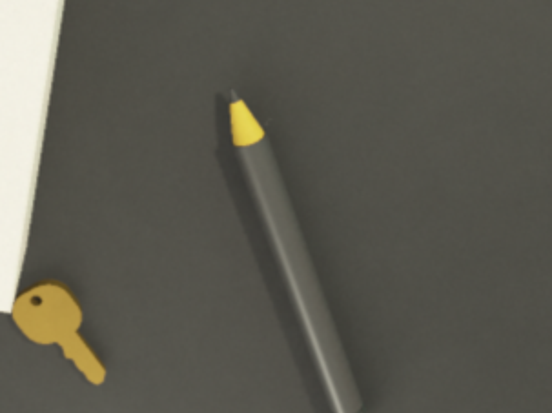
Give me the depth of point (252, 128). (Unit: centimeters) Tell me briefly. Along the camera's viewing axis, point (252, 128) is 31.4 centimeters out.
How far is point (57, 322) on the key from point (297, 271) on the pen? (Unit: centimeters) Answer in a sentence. Taking depth into account, point (57, 322) on the key and point (297, 271) on the pen are 7.9 centimeters apart.
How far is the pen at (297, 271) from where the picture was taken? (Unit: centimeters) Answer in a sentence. The z-distance from the camera to the pen at (297, 271) is 33.4 centimeters.
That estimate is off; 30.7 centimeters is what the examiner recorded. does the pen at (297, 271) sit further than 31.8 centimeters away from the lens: No
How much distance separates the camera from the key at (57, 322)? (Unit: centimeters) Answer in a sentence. The z-distance from the camera to the key at (57, 322) is 31.5 centimeters.
